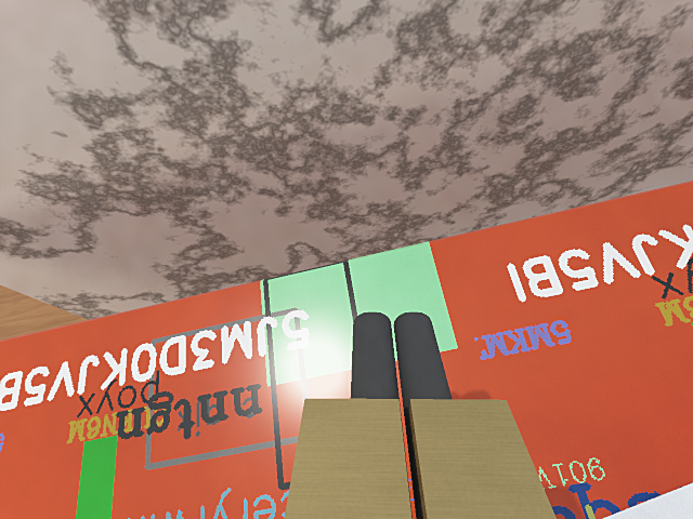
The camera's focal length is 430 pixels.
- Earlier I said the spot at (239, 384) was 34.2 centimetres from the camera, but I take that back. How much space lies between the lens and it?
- Roughly 23 centimetres.
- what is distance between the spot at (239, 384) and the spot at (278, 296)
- Roughly 5.1 centimetres.
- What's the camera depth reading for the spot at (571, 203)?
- Roughly 72.7 centimetres.
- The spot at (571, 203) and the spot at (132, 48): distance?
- Roughly 67.1 centimetres.
